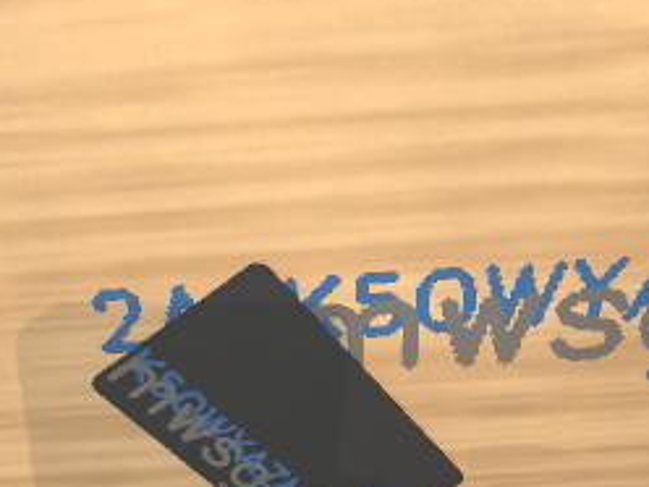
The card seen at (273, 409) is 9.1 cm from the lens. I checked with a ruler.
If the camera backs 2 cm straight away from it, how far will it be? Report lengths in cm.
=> 11.1 cm
